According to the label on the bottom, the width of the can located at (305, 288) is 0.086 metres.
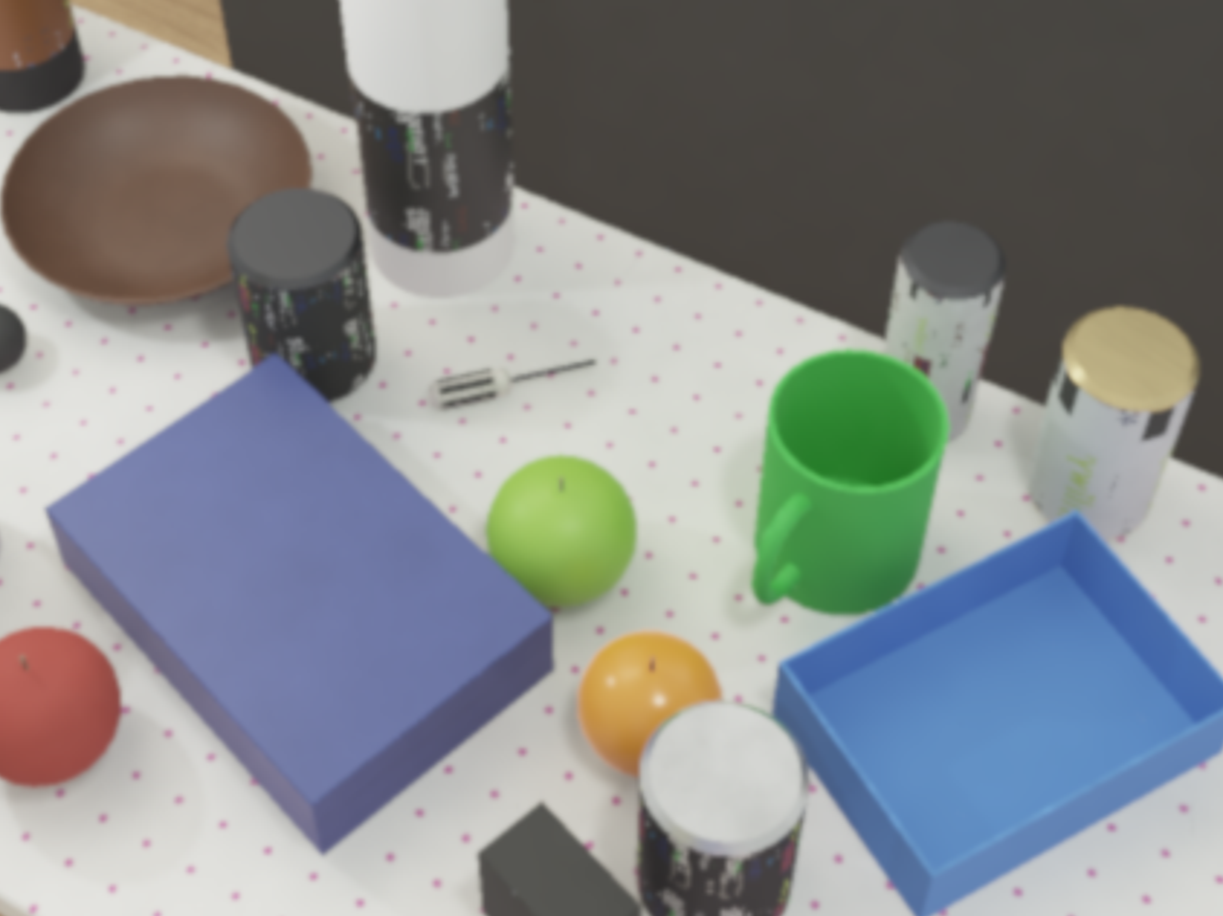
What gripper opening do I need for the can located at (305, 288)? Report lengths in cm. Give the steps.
Real size ≈ 8.6 cm (from the question)
So the width is 8.6 cm.
